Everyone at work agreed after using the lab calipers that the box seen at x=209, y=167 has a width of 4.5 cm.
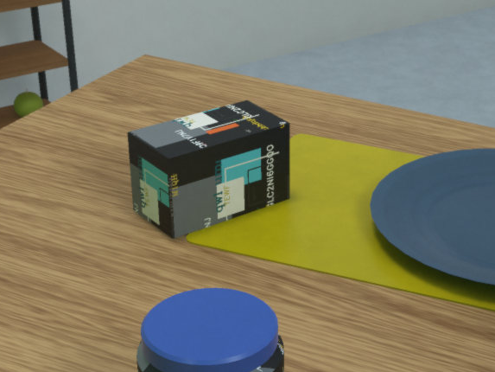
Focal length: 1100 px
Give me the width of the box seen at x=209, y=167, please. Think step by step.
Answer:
Actual size = 4.5 cm (as stated)
Answer: 4.5 cm
